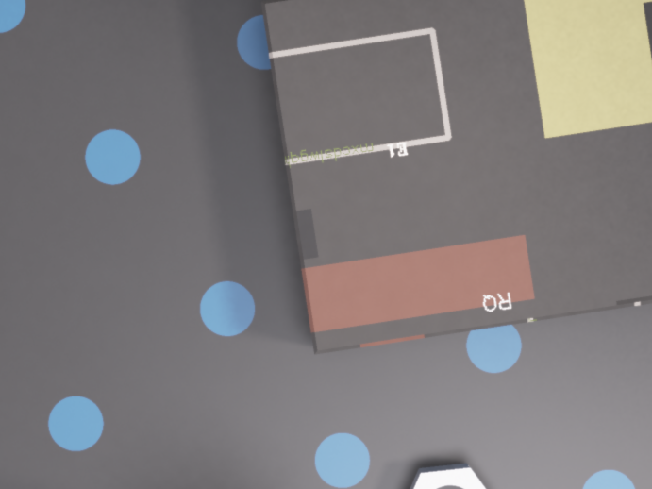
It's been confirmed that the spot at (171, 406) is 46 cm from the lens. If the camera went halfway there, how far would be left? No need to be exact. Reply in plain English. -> Going by the figure you gave, it's 23 cm.
